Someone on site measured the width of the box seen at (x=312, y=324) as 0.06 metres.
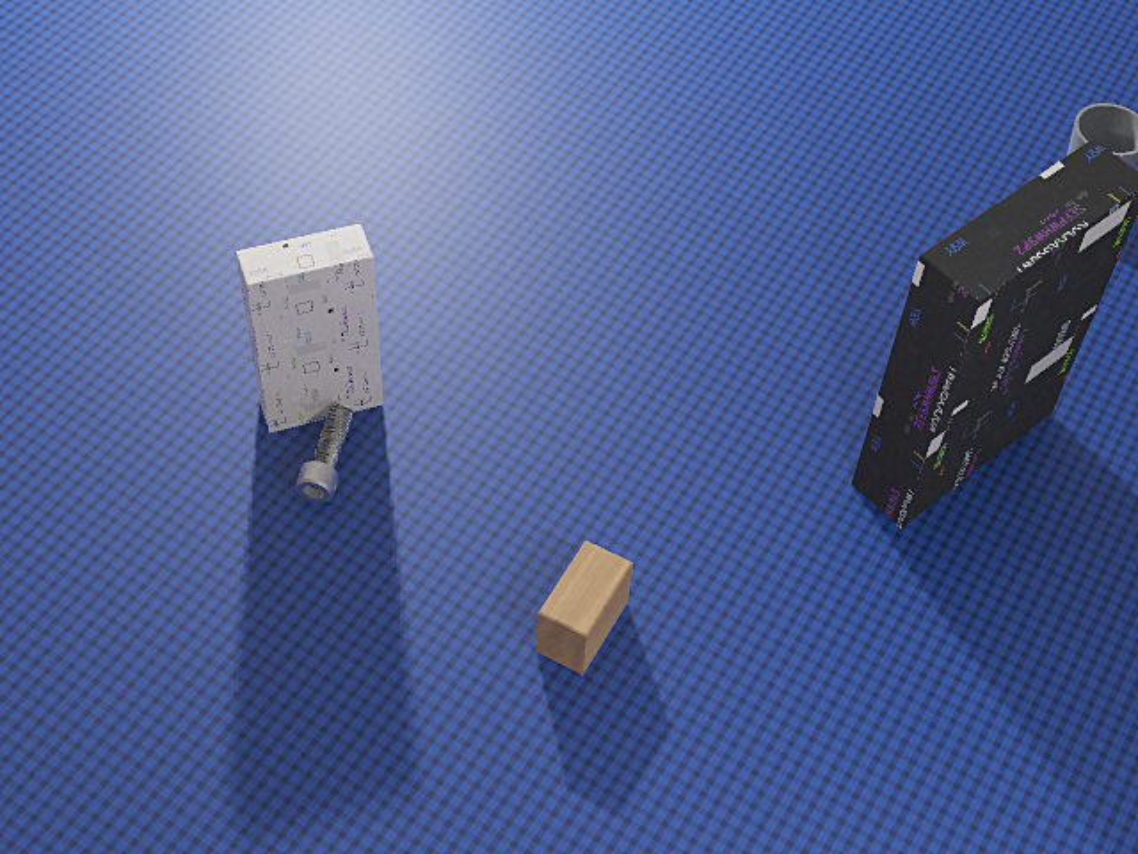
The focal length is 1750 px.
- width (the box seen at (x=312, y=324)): 0.06 metres
